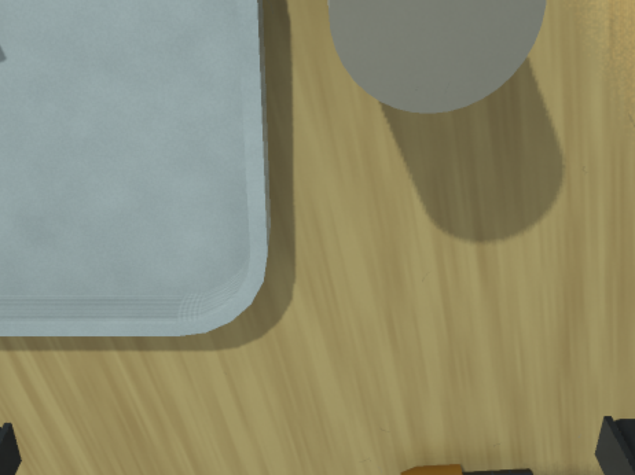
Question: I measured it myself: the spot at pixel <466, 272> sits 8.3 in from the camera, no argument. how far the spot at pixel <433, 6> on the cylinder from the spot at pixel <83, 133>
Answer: About 4 in

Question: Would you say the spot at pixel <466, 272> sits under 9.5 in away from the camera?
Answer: Yes

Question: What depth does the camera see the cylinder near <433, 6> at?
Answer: About 4.9 in

